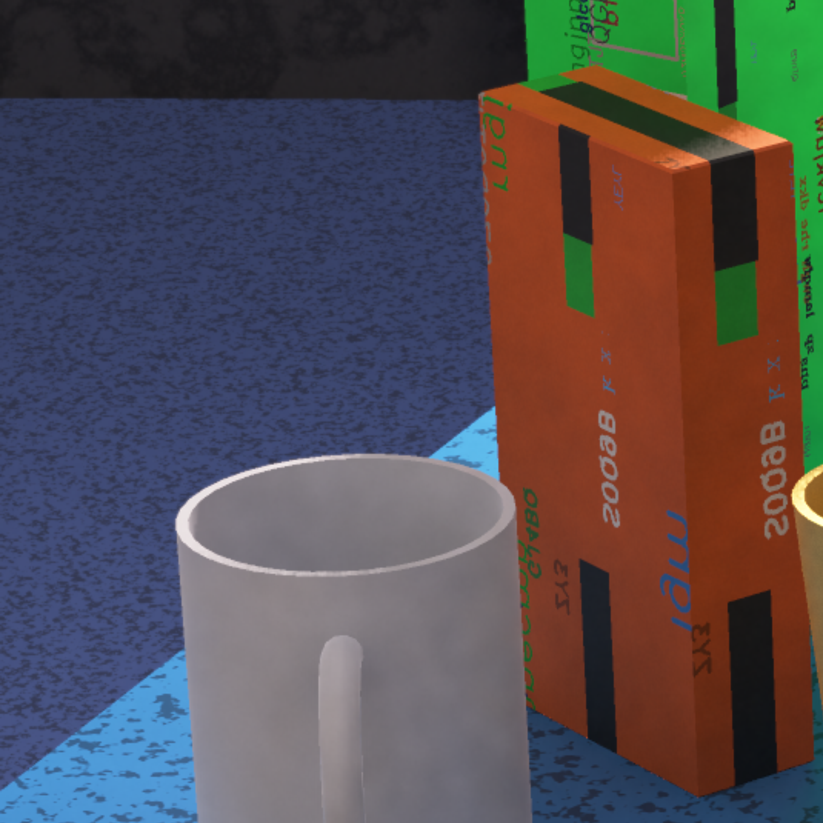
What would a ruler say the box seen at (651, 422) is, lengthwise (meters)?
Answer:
approx. 0.19m
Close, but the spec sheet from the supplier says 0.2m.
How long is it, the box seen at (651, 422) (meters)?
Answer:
0.2m
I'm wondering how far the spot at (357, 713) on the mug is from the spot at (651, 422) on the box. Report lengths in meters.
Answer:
approx. 0.17m
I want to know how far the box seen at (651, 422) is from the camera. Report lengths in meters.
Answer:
approx. 1.78m
